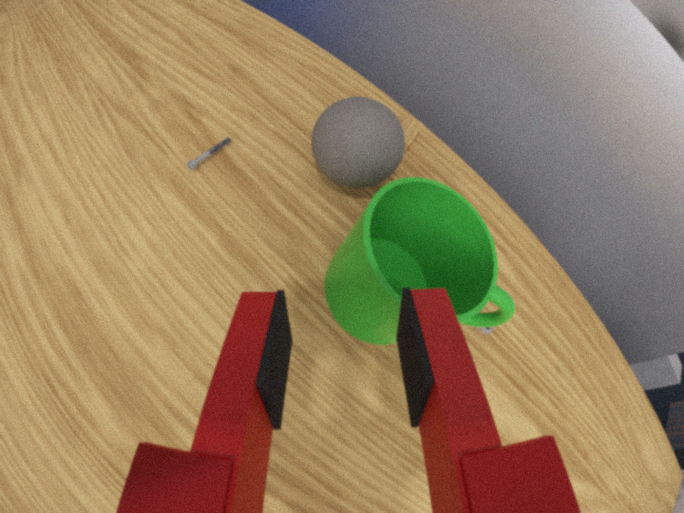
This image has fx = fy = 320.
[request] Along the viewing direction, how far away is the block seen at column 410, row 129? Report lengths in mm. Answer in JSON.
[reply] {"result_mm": 265}
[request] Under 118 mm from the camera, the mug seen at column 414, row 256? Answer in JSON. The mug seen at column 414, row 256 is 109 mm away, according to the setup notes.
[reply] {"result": true}
